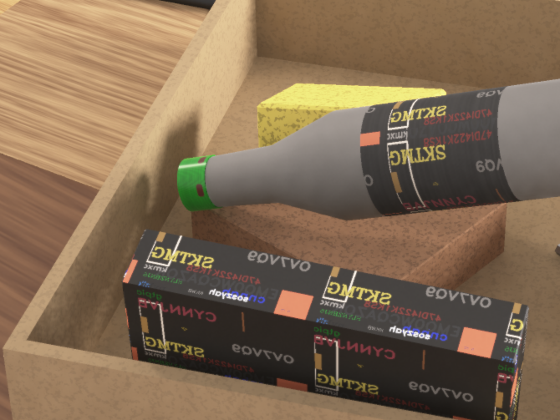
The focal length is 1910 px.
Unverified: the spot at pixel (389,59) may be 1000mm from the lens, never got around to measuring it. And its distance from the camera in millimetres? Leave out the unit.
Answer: 1242
